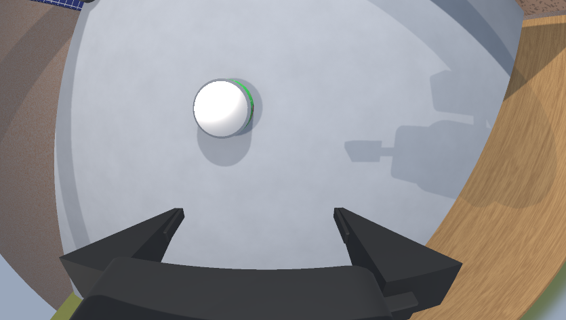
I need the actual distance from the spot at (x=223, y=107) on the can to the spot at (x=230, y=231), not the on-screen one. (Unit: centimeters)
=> 22.6
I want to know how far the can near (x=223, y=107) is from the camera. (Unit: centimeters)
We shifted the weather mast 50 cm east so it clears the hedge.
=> 30.9
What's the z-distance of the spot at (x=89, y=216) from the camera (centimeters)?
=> 41.6
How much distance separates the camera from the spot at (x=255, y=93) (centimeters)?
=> 33.7
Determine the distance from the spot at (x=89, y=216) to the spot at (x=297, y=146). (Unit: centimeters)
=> 50.6
